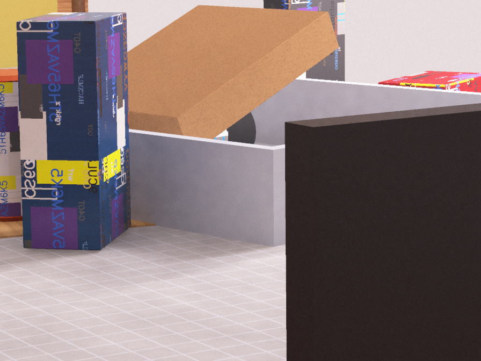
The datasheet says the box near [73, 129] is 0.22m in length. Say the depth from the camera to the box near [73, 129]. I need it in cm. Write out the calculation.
True span = 22.0 cm (given)
Edge pixels: (71, 12), (76, 249)
Span in pixels = √((76 - 71)² + (249 - 12)²) = 237 px
Focal length ≈ 1730 px
Depth = focal length · true span / span in pixels = 1730 · 22.0 / 237 = 160.6 cm
